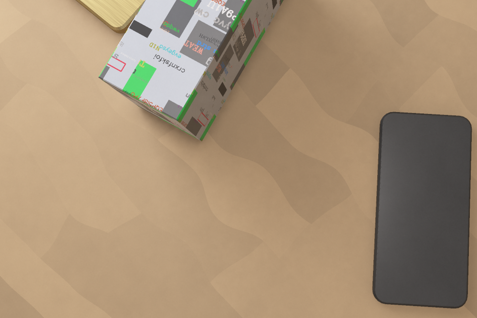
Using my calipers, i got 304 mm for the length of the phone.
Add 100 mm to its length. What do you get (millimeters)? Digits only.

404

